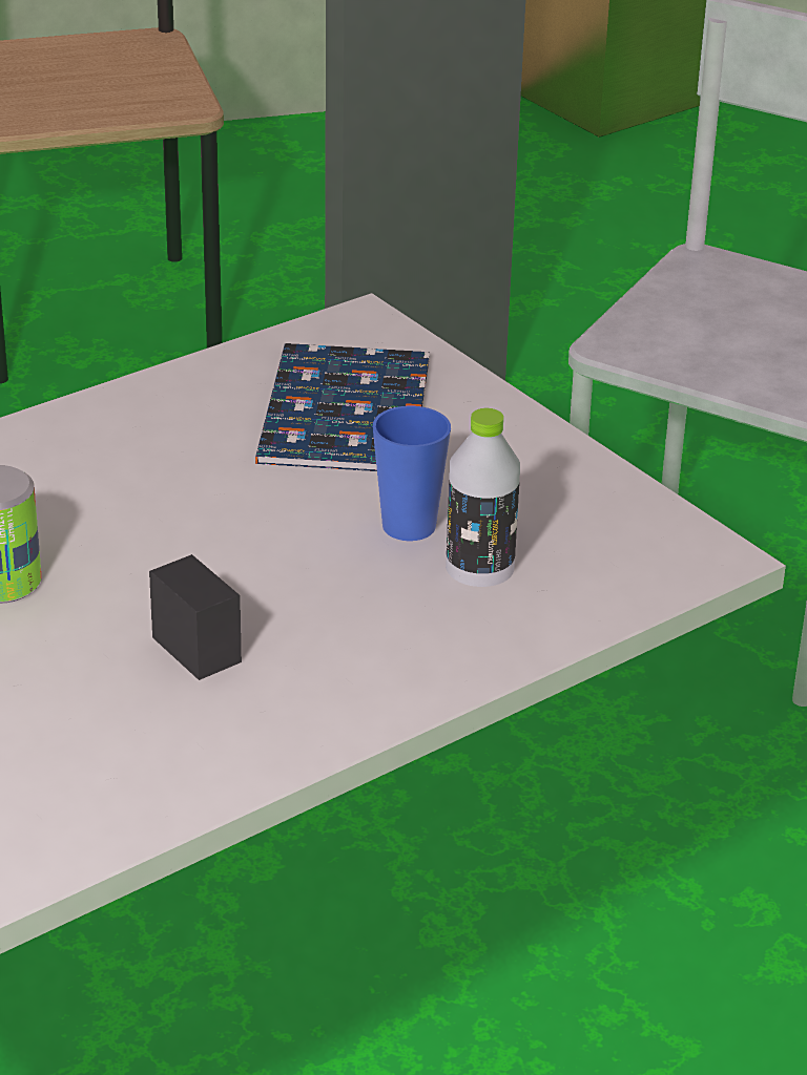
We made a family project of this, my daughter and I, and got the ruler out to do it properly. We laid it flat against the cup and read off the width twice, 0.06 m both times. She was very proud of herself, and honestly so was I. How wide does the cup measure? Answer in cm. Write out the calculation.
True size: about 6.0 cm (as stated)
No estimate is needed, so the answer is 6.0 cm.
